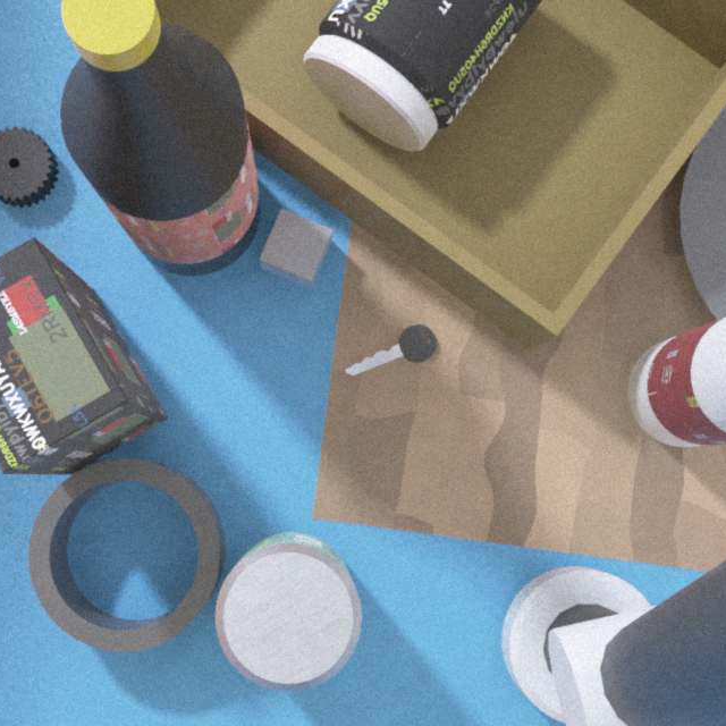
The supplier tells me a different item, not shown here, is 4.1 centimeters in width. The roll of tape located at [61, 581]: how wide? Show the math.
Depth ≈ 63.9 cm
Edge pixels: (55, 623), (196, 482)
Span in the image = √((196 - 55)² + (623 - 482)²) = 199 px
Focal length ≈ 1260 px
Real span = depth × span in the image / focal length = 63.9 × 199 / 1260 = 10.1 cm
